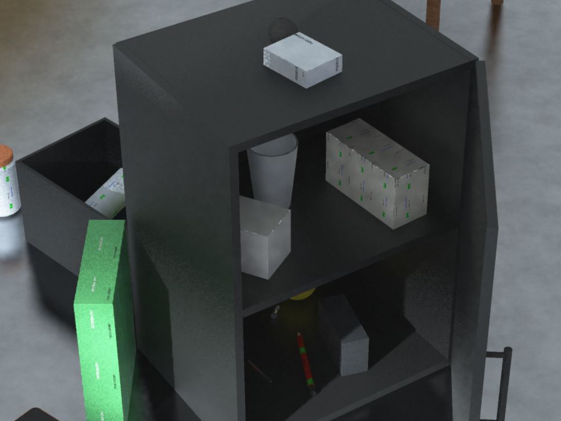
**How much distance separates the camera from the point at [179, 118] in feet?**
6.6 feet.

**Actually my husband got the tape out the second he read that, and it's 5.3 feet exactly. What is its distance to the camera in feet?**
5.3 feet.

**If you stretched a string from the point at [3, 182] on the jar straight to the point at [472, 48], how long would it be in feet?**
2.9 feet.

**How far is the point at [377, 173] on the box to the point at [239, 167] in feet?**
0.7 feet.

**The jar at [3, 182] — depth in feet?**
7.1 feet.

